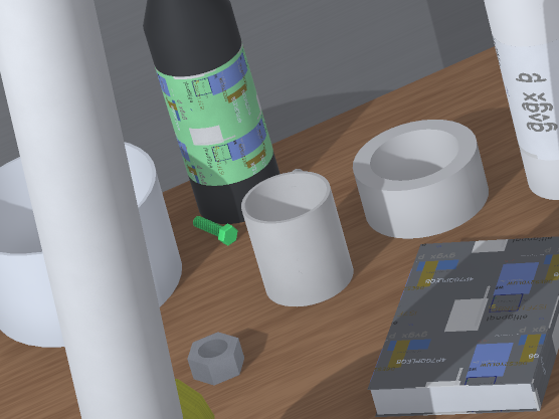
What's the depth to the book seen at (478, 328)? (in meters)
2.56 m
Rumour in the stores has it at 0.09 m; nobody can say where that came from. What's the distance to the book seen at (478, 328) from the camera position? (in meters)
2.56 m
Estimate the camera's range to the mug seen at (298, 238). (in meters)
2.66 m
